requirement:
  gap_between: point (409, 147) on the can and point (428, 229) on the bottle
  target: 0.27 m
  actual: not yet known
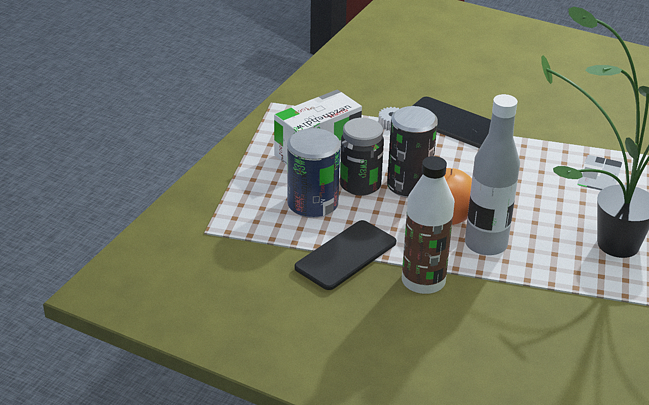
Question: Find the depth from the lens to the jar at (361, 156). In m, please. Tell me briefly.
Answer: That's 1.58 m.

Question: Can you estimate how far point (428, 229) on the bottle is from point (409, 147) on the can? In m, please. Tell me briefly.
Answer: It's about 0.21 m.

